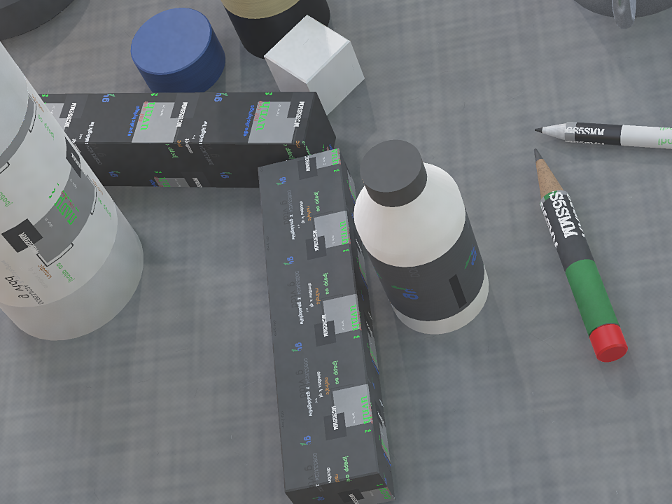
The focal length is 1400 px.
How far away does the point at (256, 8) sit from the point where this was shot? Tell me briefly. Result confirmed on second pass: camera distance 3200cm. It looks closer to 83.5cm, so I'd double-check that 3200cm.
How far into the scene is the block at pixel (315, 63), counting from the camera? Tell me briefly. 81.6cm from the camera.
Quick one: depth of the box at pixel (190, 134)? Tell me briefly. 80.1cm, roughly.
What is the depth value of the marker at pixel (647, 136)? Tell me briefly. Maybe 76.4cm.
